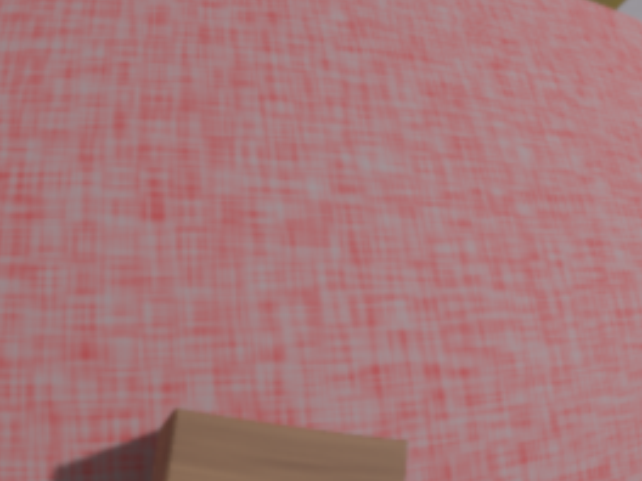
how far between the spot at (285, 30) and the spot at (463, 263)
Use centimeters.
12
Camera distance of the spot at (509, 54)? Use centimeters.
28.1
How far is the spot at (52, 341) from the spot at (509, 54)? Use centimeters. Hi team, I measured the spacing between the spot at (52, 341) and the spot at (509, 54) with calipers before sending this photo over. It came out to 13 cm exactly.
13
